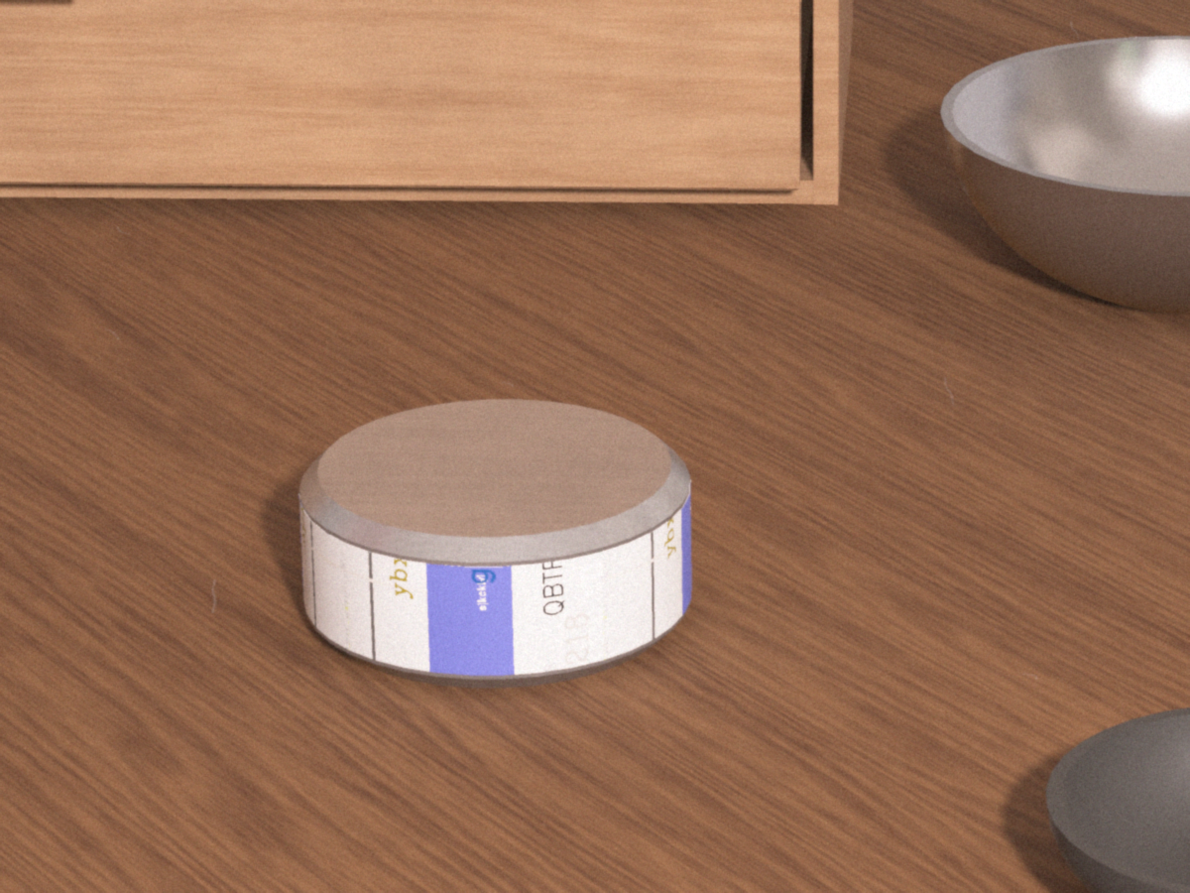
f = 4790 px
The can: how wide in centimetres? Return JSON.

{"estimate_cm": 8.4}

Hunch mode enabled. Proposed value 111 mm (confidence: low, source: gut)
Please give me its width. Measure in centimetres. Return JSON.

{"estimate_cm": 8.4}

